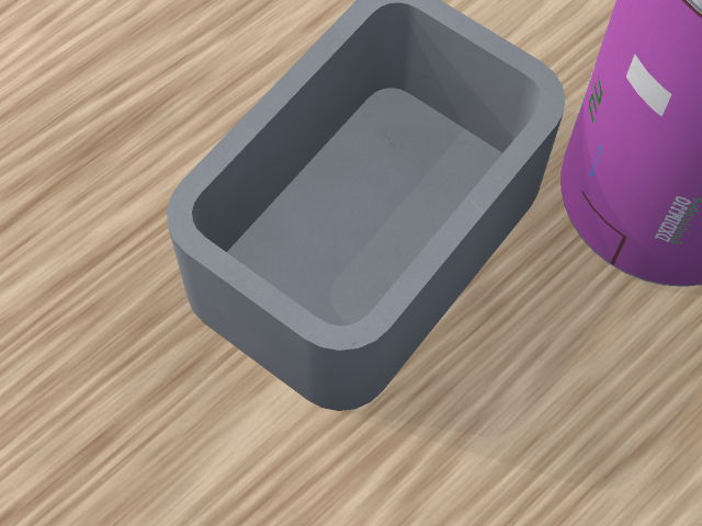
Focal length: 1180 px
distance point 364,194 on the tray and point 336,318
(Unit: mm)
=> Approx. 42 mm
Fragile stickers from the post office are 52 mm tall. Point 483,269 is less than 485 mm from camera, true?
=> Yes
